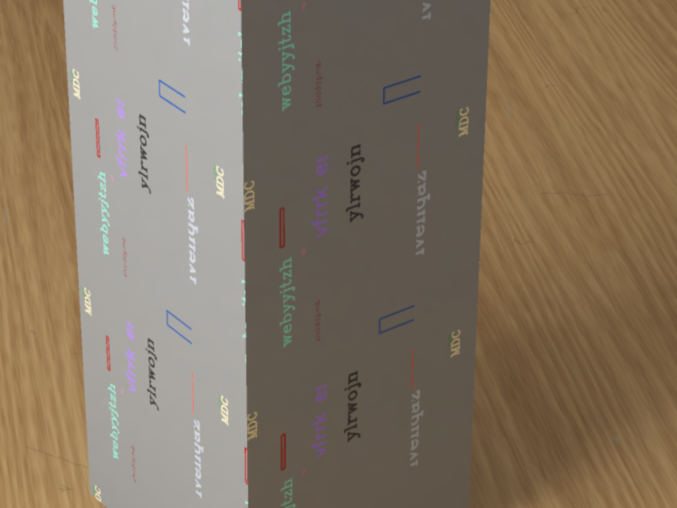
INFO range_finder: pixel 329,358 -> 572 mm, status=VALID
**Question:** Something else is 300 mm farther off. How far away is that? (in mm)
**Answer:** 872 mm

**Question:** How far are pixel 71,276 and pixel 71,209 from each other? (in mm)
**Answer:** About 43 mm

